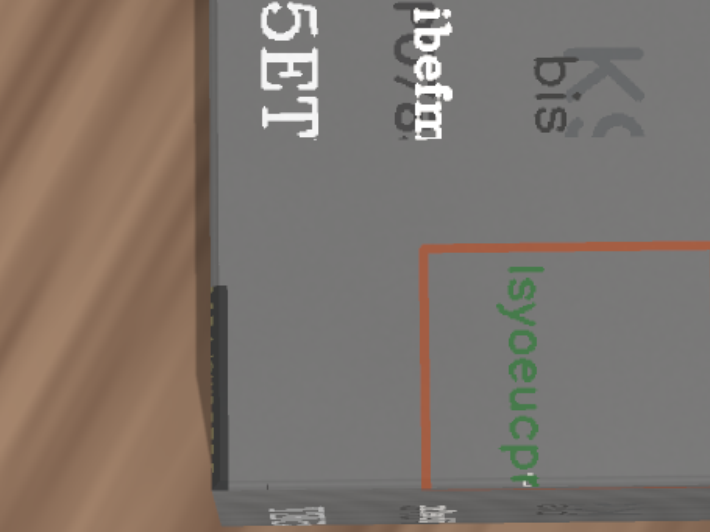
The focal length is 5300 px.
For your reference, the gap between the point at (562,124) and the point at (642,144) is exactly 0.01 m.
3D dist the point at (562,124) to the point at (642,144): 0.01 m.
